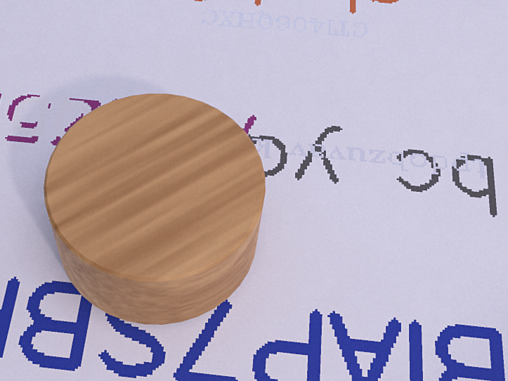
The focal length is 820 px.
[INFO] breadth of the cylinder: 5 cm
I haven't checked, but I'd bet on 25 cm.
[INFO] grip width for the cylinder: 5 cm
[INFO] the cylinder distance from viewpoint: 20 cm
